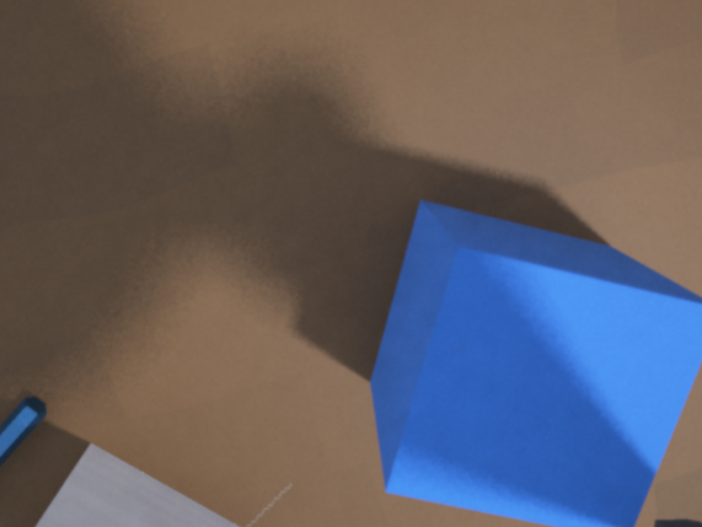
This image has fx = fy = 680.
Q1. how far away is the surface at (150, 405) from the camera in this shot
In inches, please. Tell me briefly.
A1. Around 5.3 in.

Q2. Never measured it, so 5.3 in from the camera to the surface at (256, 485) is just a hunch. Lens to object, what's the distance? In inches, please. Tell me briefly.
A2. About 5.5 in from the camera.

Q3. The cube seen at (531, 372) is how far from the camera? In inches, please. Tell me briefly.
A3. Estimated at 3.7 in.

